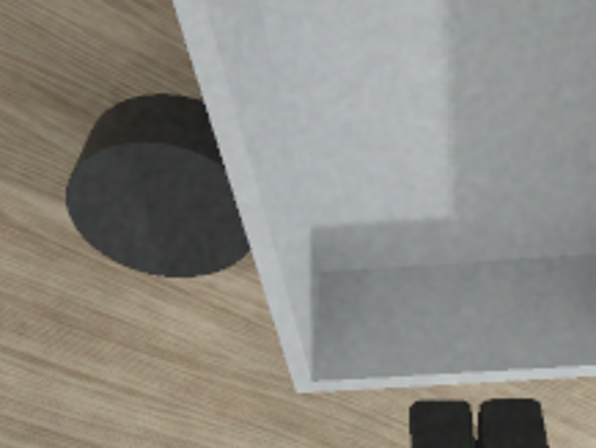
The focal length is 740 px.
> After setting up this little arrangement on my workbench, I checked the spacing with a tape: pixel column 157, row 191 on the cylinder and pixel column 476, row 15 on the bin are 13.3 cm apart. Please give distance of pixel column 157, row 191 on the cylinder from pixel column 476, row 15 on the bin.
13.3 cm
